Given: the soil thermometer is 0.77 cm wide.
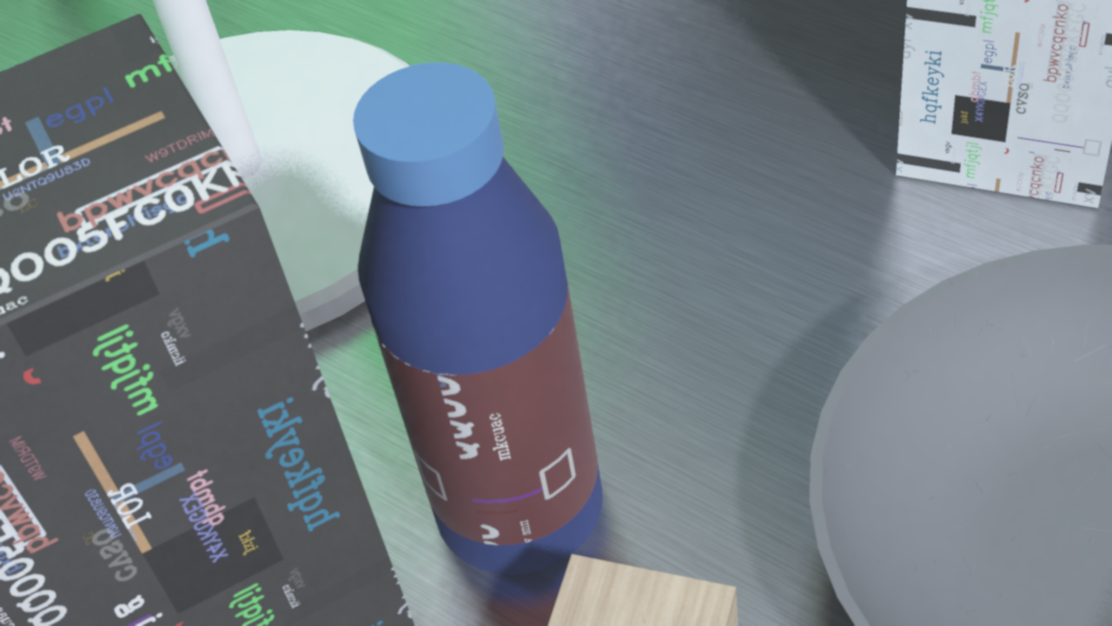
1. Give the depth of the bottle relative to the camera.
35 cm
